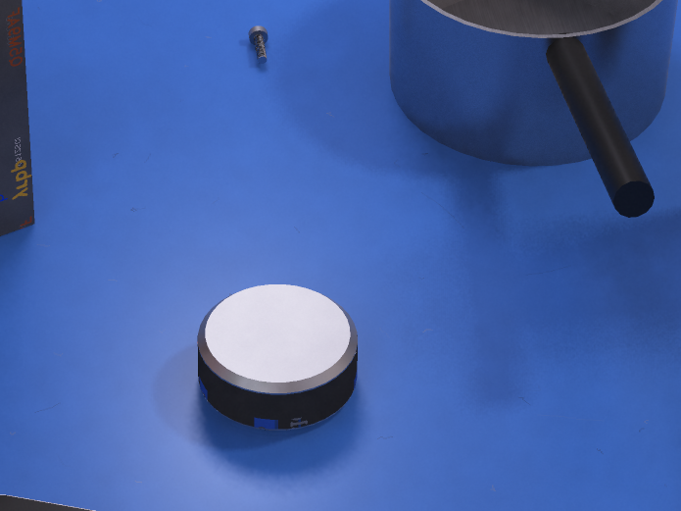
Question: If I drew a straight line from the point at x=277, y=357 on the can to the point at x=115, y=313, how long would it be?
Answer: 12 centimeters

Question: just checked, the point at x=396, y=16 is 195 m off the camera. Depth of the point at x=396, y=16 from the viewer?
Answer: I think there's been a mix-up: it looks like 195 centimeters, not 195 m.

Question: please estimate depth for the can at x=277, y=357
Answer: 177 centimeters

